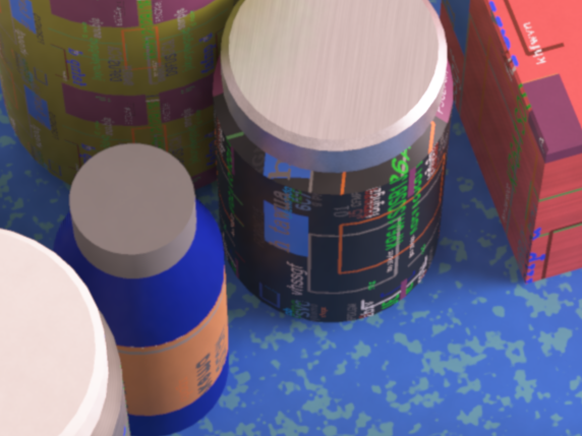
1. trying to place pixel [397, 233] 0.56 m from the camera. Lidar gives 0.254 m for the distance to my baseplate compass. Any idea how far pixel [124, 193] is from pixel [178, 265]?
0.023 m
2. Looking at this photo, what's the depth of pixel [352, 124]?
0.702 m
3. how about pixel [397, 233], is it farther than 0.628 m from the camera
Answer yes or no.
yes
